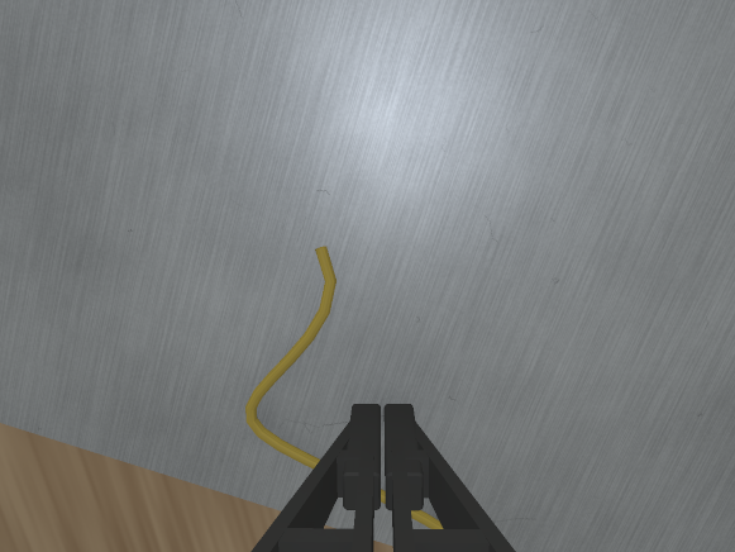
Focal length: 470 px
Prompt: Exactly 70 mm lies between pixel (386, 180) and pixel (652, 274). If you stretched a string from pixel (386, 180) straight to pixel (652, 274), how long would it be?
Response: 70 mm

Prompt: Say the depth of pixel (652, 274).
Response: ~116 mm

